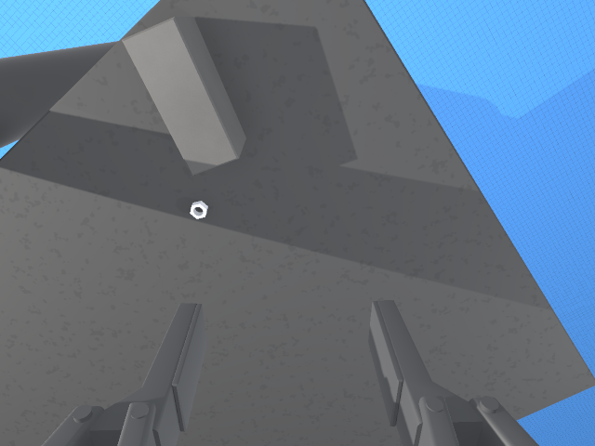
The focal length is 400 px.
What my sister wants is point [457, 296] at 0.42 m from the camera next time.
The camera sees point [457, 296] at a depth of 0.495 m.
